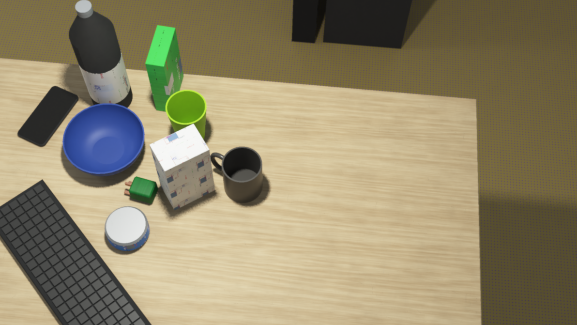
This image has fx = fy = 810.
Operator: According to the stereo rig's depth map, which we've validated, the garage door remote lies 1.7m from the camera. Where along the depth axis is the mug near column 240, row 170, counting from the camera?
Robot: 1.69m
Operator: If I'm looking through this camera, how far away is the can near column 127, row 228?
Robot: 1.59m
